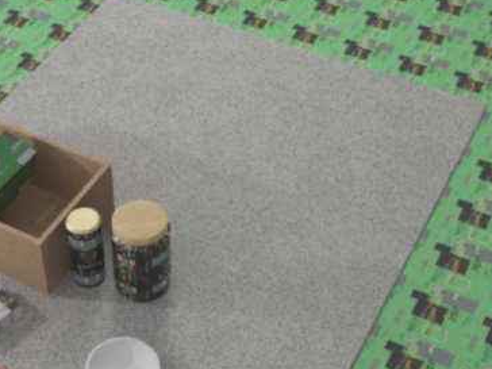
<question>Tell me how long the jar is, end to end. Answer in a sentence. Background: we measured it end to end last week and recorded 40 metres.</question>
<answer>Roughly 0.16 metres. The 40 metres figure must have the wrong number or unit.</answer>
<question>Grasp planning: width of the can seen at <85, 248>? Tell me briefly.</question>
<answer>About 0.05 metres across.</answer>
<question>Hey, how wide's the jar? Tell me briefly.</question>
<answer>Roughly 0.08 metres.</answer>
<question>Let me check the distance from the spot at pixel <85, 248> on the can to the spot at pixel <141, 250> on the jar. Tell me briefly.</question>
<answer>Around 0.09 metres, point to point.</answer>
